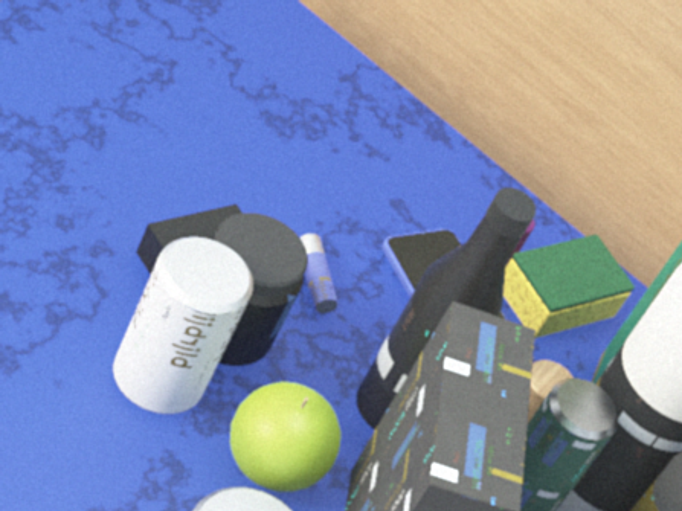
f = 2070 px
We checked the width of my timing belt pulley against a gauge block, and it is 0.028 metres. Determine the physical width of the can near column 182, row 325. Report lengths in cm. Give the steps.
Depth: about 140.3 cm
Edges: (139, 305), (225, 347)
Span in pixels = sqrt((225 - 139)^2 + (347 - 305)^2) = 96 px
True span = depth * span in pixels / focal length = 140.3 * 96 / 2070 = 6.5 cm
